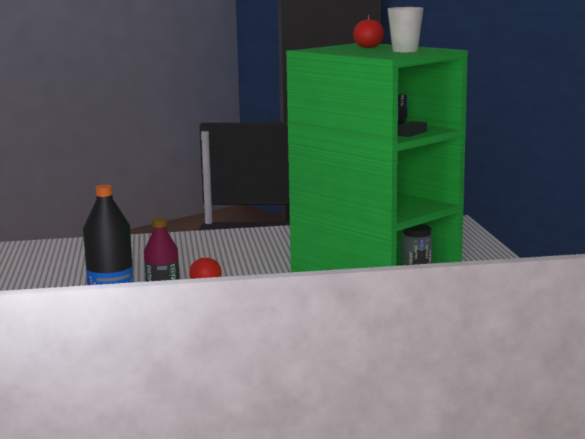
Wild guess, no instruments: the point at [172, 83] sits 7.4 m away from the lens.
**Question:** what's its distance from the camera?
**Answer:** 5.54 m.

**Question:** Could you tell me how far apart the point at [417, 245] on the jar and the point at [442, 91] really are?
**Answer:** 0.34 m.

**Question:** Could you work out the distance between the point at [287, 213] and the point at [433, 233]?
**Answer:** 2.76 m.

